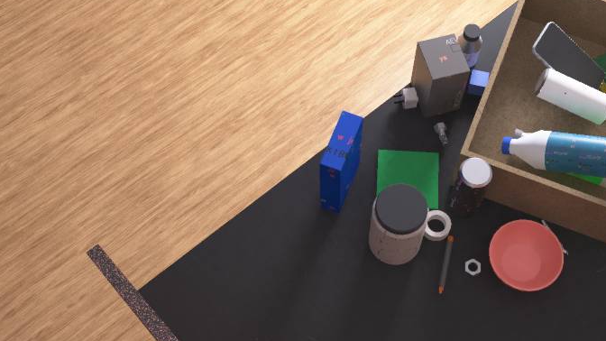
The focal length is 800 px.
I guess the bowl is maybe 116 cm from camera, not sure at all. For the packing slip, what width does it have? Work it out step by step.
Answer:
Distance from the camera ≈ 133.6 cm
Opposite edges: (490, 255), (563, 255)
Size in the image = 563 - 490 = 73 px
Physical size = distance from the camera * size in the image / focal length = 133.6 * 73 / 800 = 12.2 cm
